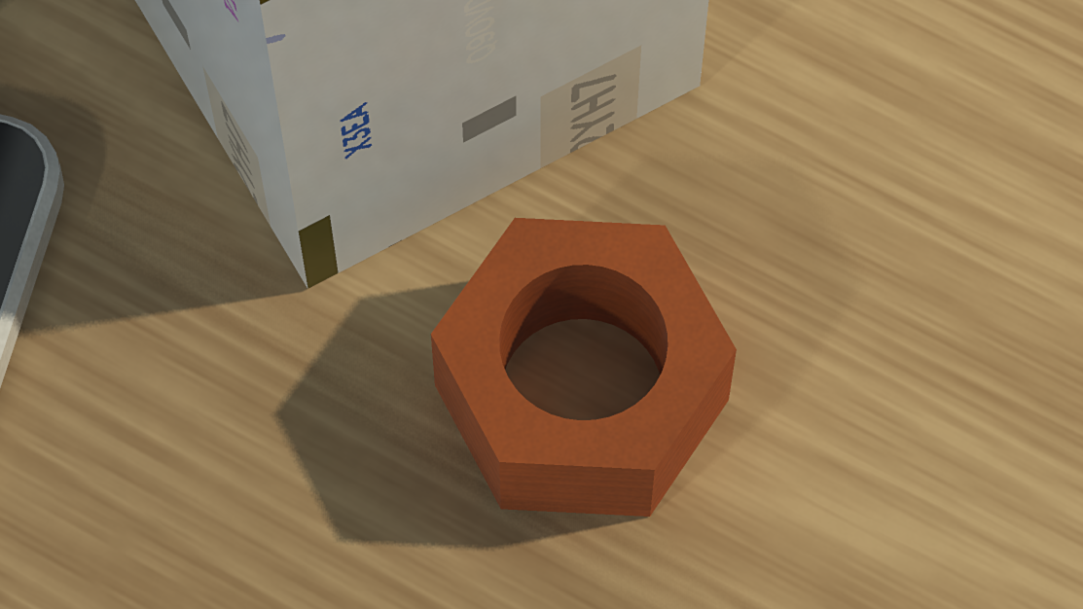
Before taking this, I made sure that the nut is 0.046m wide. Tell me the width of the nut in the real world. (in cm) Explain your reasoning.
Actual size ≈ 4.6 cm (given)
Answer: 4.6 cm
